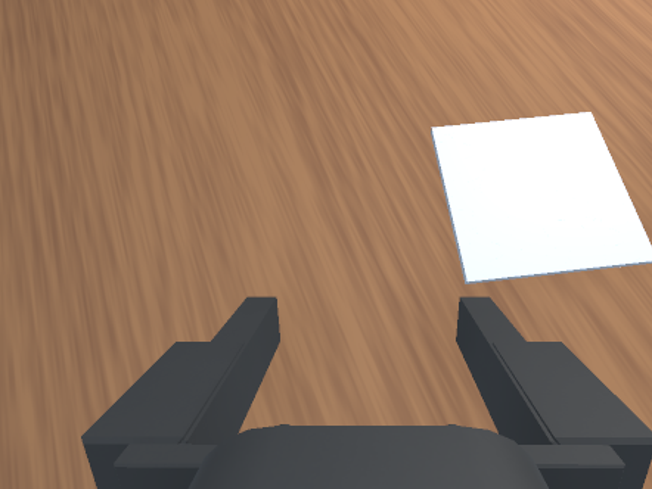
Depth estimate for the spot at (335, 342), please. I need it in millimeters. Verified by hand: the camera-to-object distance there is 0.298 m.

298 millimetres

